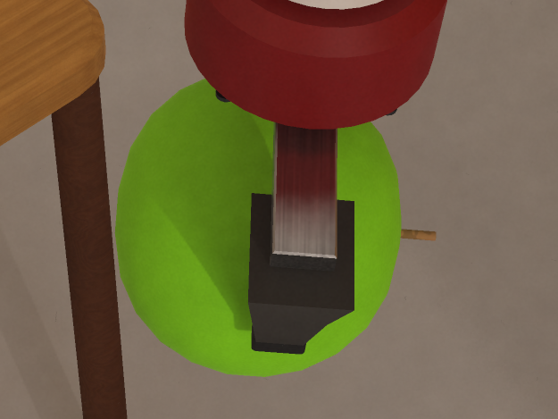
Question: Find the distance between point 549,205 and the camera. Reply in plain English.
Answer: Around 70 in.

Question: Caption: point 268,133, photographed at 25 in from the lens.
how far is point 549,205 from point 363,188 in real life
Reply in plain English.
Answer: Straight line: 51.7 in.

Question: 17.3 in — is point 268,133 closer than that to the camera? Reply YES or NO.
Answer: NO

